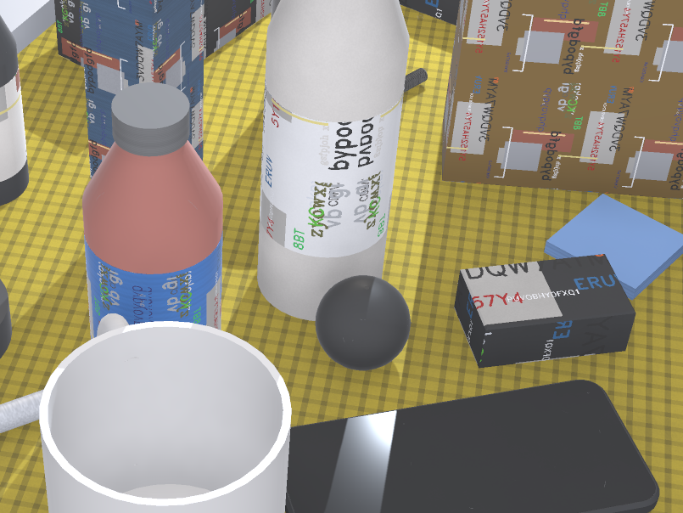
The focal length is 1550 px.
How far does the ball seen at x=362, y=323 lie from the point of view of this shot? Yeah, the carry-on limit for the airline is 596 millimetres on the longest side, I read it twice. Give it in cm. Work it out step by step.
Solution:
Actual size ~ 4.2 cm
Edges: (316, 322), (410, 322)
Apparent size = 410 - 316 = 94 px
Distance = focal length * actual size / apparent size = 1550 * 4.2 / 94 = 69.3 cm
